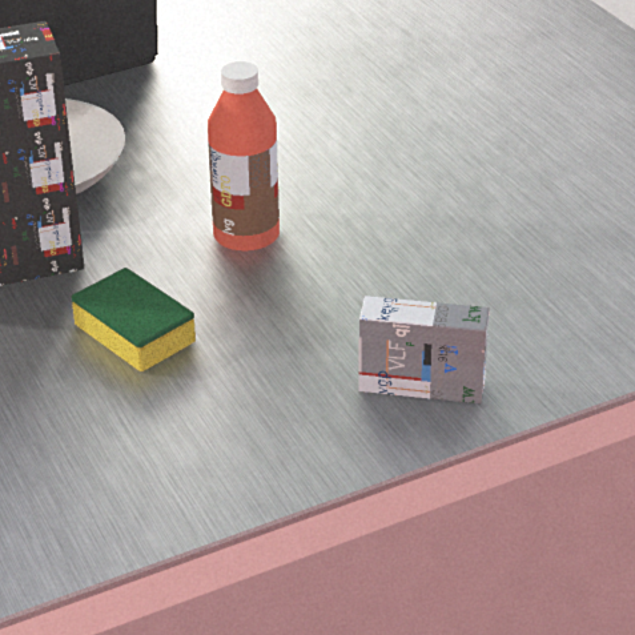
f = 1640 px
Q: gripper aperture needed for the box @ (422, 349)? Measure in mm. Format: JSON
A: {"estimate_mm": 90}
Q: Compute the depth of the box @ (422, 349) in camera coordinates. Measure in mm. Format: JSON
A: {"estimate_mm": 1178}
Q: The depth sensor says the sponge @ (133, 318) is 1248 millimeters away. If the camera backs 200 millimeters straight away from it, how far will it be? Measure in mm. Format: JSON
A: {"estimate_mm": 1448}
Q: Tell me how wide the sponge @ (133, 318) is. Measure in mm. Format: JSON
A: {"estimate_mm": 62}
